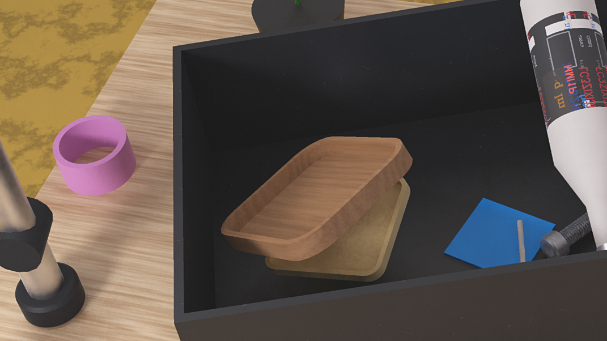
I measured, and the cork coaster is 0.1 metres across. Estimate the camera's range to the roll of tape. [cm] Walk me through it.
Real size ≈ 9.0 cm
Edge pixels: (59, 168), (130, 142)
Apparent size = √((130 − 59)² + (168 − 142)²) = 76 px
Focal length ≈ 1290 px
Depth = focal length × real size / apparent size = 1290 × 9.0 / 76 = 152.8 cm
